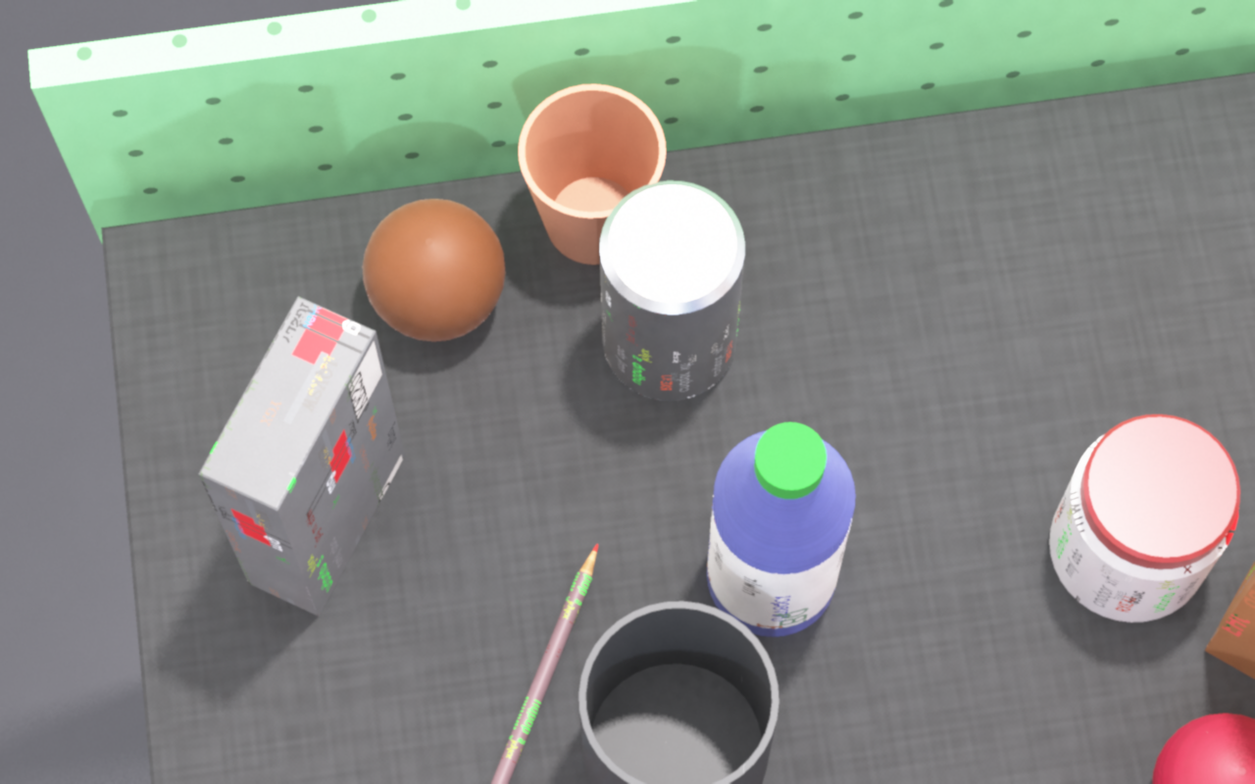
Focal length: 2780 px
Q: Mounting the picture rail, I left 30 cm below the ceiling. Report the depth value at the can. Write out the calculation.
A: Real size ≈ 6.4 cm
Opposite edges: (601, 291), (740, 291)
Size in the image = 740 - 601 = 139 px
Distance = focal length * real size / size in the image = 2780 * 6.4 / 139 = 128.0 cm
